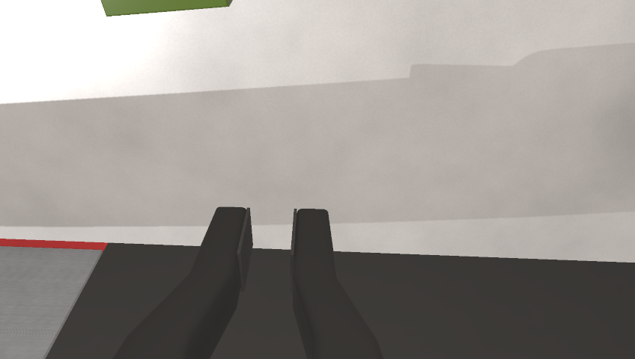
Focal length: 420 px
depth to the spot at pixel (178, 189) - 23.9cm.
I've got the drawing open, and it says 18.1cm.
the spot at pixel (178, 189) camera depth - 18.1cm.
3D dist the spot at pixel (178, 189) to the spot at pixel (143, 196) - 1.6cm.
